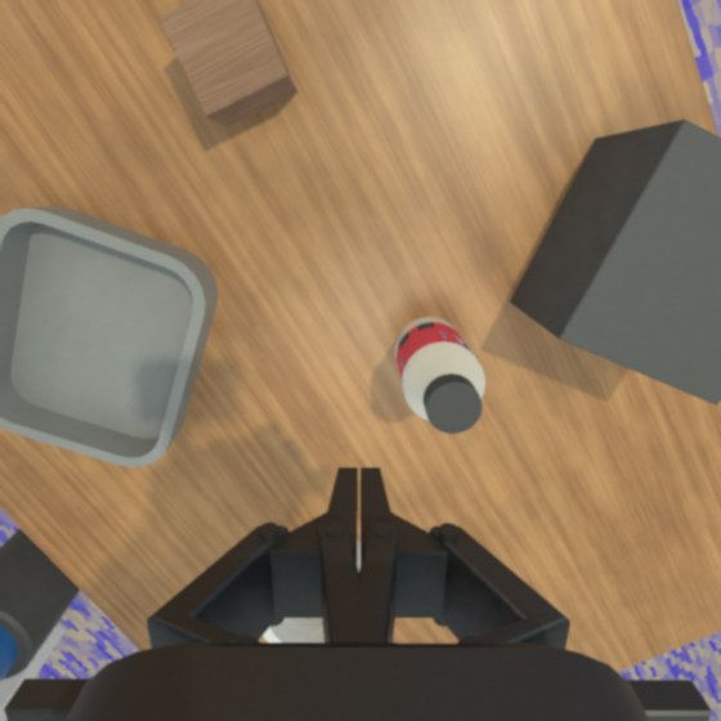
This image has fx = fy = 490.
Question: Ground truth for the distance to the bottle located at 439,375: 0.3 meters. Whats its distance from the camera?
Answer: Based on your figure, 0.3 meters.

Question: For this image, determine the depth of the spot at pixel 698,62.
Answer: The camera is 1.19 meters from the spot at pixel 698,62.

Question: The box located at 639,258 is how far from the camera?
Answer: The camera is 0.27 meters from the box located at 639,258.

